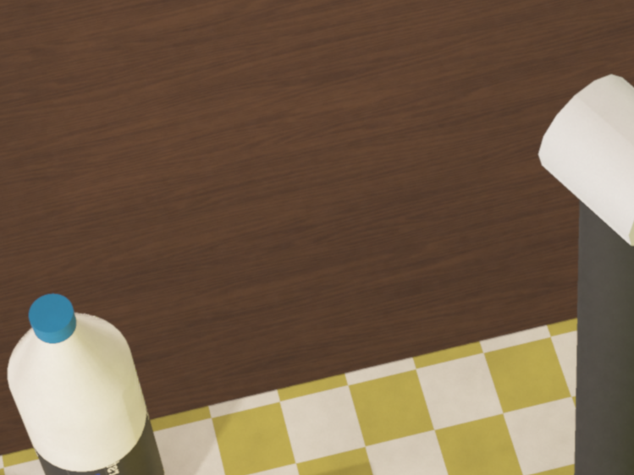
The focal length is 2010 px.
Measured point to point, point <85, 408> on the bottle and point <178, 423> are 0.9 ft apart.
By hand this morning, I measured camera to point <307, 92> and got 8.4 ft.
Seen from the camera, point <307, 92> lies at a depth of 8.4 ft.
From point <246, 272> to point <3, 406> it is 1.1 ft.
